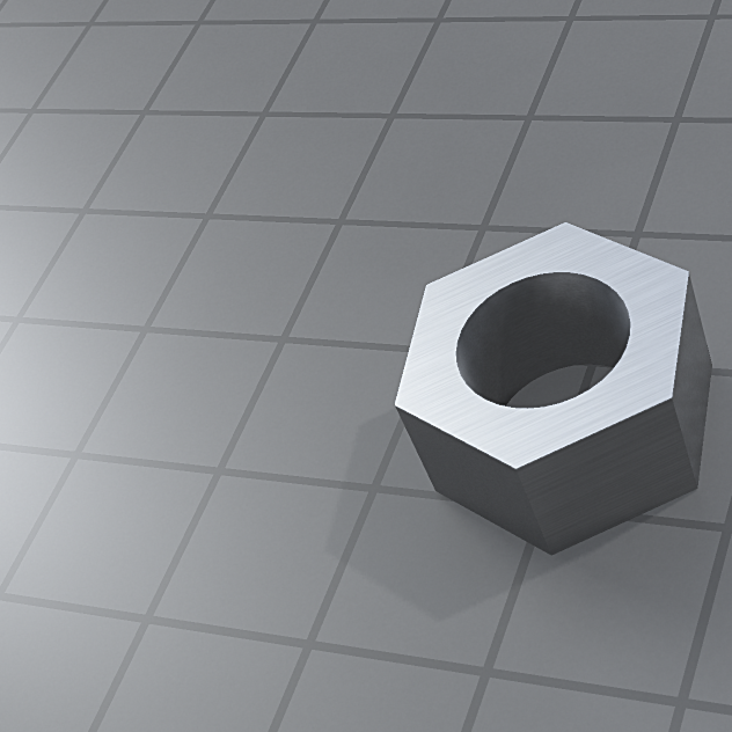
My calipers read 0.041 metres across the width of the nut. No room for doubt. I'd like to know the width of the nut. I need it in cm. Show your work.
True size = 4.1 cm (given)
Answer: 4.1 cm
